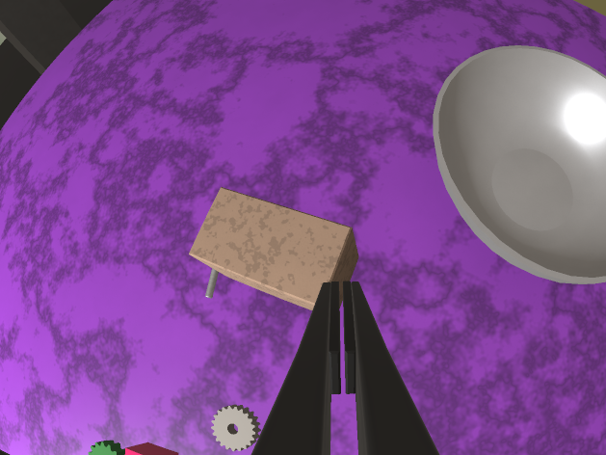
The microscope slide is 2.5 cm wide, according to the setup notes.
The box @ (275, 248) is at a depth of 17.4 cm.
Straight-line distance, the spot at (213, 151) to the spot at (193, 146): 2.2 cm.
